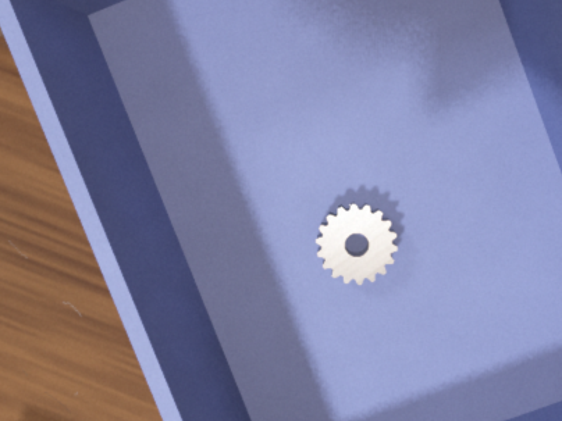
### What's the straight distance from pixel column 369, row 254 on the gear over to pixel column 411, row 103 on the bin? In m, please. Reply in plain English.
I'd say 0.052m.

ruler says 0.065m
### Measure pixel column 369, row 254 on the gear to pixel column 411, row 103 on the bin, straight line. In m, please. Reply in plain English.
Based on your figure, 0.065m.

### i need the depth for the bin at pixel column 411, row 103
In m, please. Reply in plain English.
0.288m from the camera.

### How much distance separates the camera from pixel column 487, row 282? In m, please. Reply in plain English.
0.294m from the camera.

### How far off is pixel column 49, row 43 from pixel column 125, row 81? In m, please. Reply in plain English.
I get 0.06m.

